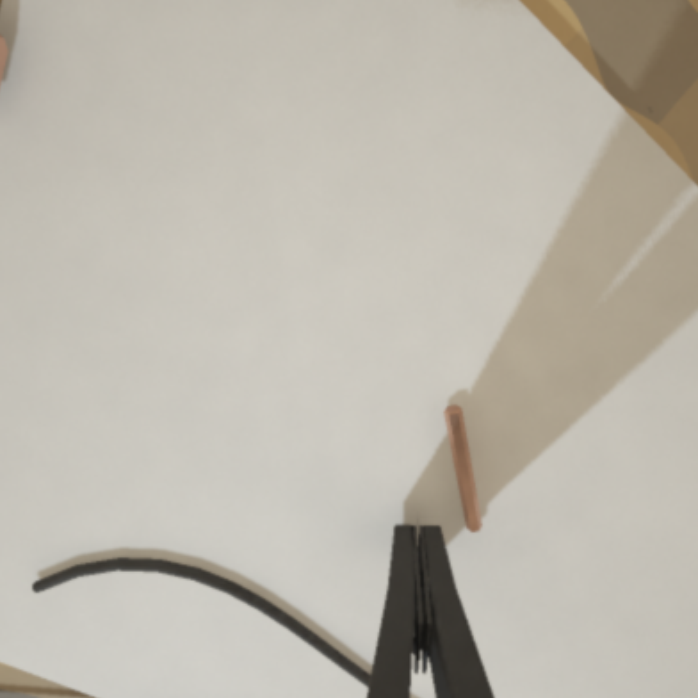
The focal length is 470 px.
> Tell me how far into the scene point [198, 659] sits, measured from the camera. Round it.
about 19 centimeters
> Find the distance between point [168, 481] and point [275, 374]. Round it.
about 5 centimeters
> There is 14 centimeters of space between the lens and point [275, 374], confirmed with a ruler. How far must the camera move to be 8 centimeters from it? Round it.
6 centimeters
